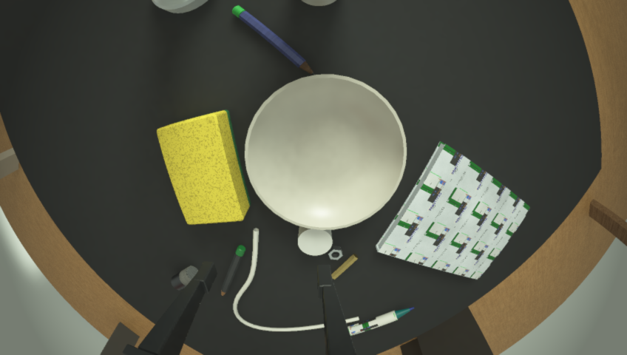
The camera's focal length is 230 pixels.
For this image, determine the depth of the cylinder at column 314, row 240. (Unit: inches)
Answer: 9.9 inches
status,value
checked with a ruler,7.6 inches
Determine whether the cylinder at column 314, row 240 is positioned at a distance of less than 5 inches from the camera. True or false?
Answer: false
